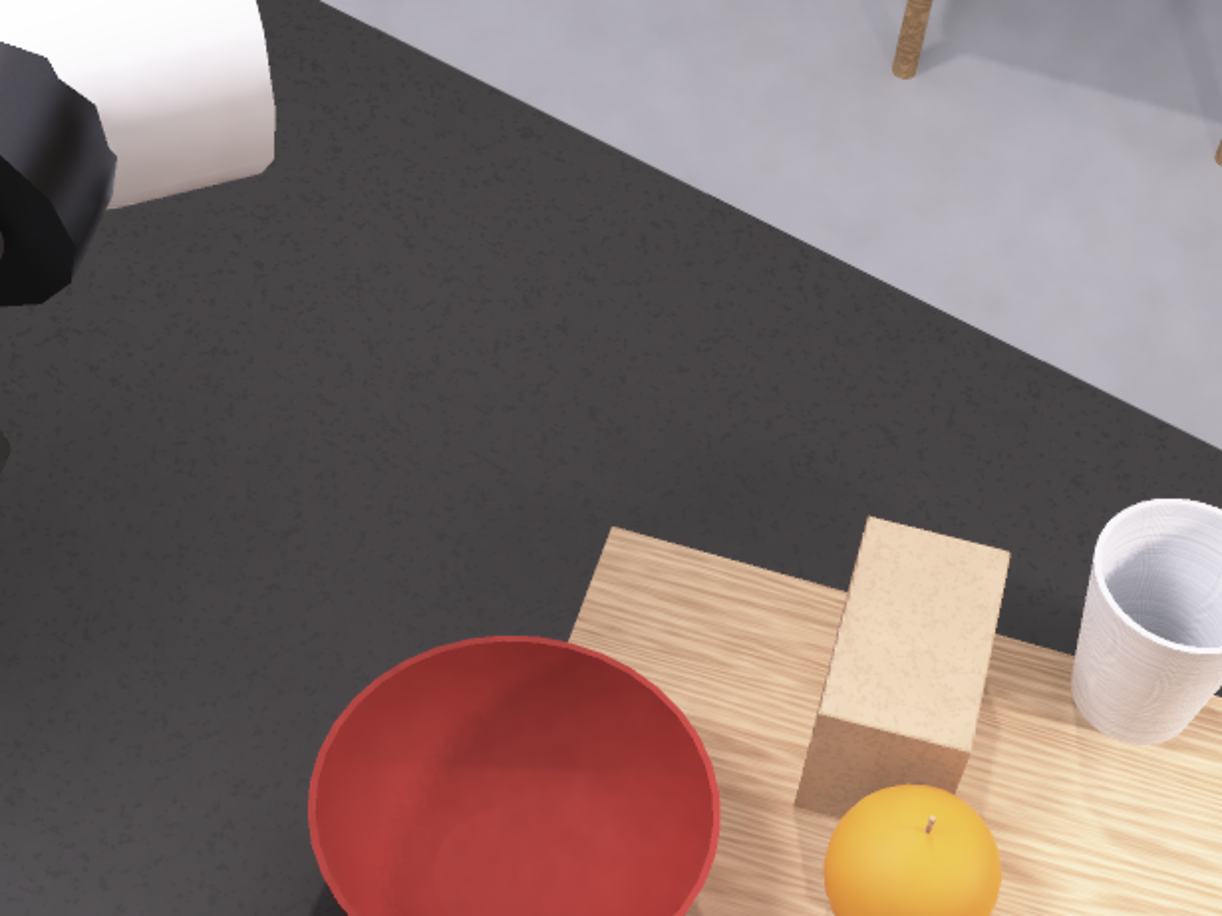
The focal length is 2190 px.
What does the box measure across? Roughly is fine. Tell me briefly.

Looks like 6 cm.

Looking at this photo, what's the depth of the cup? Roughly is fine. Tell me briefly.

I'd estimate 100 cm.

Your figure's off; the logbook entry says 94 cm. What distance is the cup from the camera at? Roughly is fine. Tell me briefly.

It's 94 cm away.

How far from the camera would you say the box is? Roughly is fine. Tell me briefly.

Depth: 86 cm.

